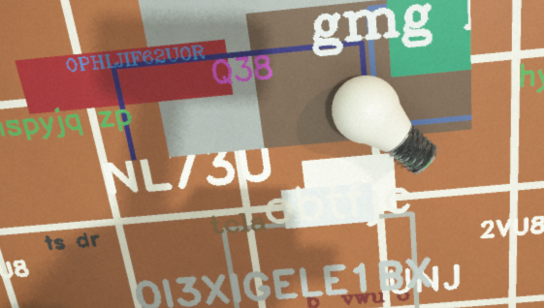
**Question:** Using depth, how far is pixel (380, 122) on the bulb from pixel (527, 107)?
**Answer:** Estimated: 2.4 inches.

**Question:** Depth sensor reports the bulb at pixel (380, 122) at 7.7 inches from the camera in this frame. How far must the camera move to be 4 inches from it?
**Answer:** Going by the figure you gave, it's 3.7 inches.

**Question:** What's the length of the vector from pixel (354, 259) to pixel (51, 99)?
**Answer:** It comes to 5.2 inches.

